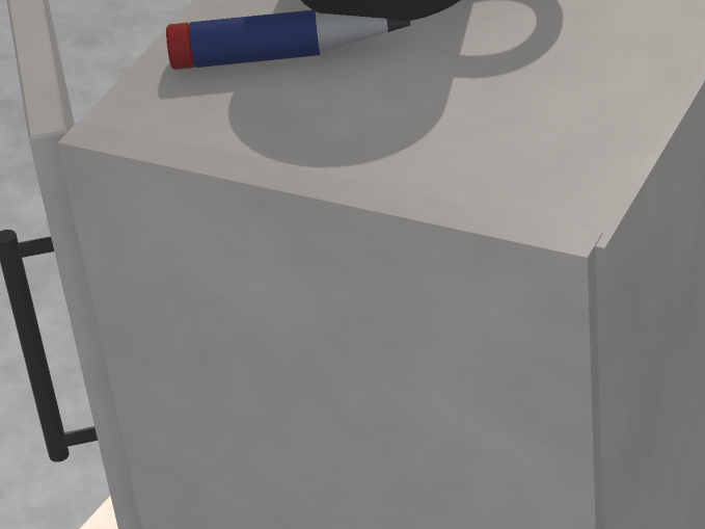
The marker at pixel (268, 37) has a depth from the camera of 83.8cm.
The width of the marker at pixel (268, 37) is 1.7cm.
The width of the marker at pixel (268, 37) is 1.7cm.
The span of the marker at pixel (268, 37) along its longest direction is 9.4cm.
